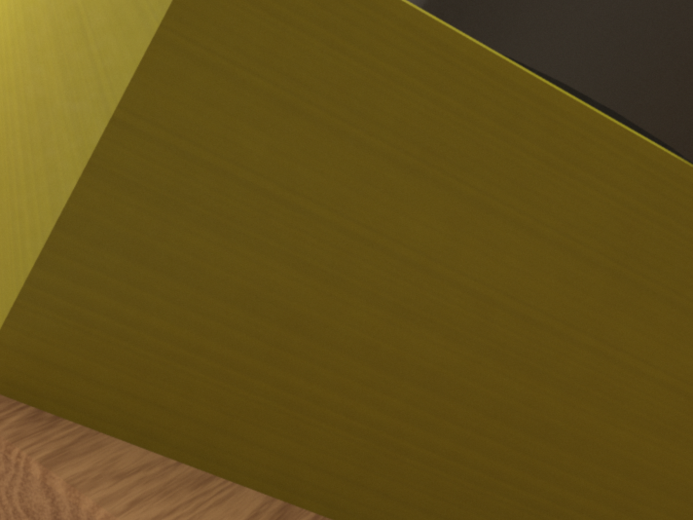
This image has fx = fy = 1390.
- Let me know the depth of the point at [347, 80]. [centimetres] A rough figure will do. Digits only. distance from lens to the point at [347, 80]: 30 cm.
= 30
